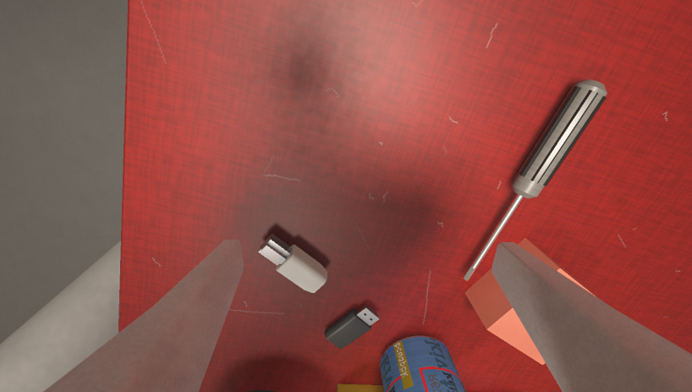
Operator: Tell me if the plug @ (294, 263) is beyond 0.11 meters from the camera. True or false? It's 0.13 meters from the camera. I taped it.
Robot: true
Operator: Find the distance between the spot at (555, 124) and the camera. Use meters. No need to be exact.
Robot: 0.12 meters
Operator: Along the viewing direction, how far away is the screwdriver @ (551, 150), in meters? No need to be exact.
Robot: 0.12 meters
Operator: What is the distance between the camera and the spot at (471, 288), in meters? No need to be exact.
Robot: 0.15 meters
